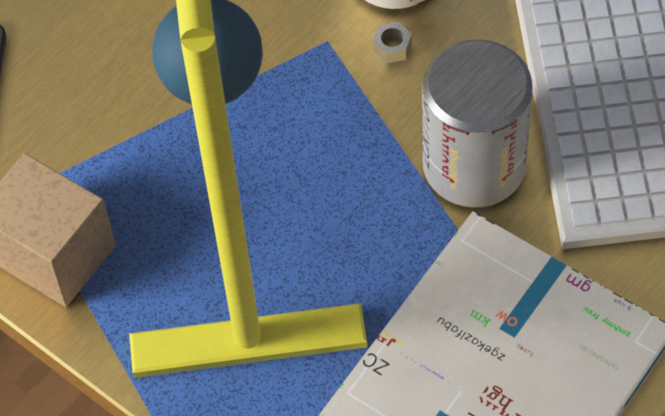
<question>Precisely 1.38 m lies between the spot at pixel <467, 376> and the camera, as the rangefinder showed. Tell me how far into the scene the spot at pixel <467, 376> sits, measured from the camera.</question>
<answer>1.38 m, as you mentioned.</answer>
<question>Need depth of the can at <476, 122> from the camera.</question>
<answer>It's 1.37 m away.</answer>
